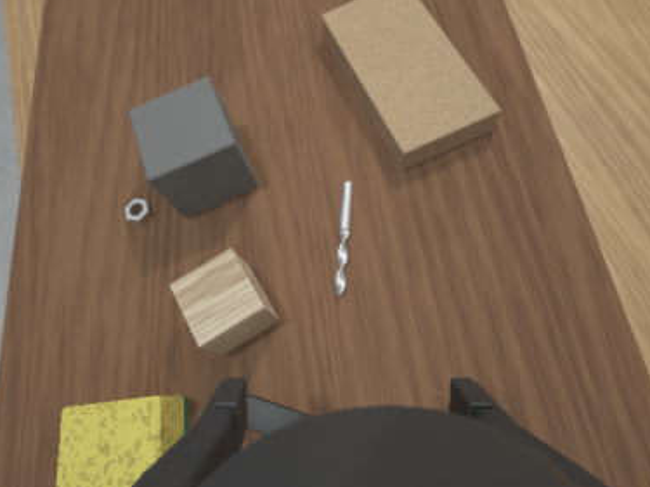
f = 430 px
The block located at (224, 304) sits 23 cm from the camera.
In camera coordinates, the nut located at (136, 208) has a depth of 30.2 cm.
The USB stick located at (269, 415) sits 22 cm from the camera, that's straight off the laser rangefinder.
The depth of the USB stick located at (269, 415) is 22 cm.
